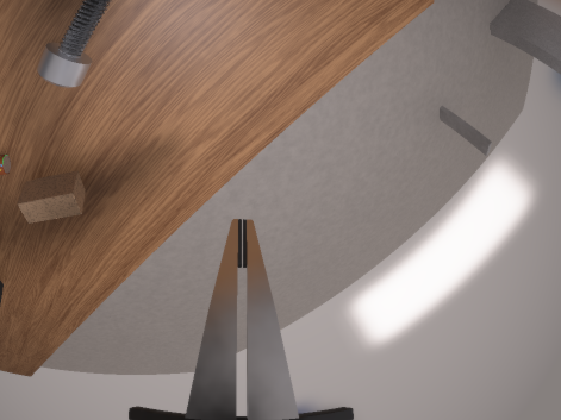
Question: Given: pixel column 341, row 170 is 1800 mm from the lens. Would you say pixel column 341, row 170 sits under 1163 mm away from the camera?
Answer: No

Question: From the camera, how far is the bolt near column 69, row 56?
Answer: About 105 mm

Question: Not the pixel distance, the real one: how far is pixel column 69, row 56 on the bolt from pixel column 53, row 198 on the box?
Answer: About 124 mm

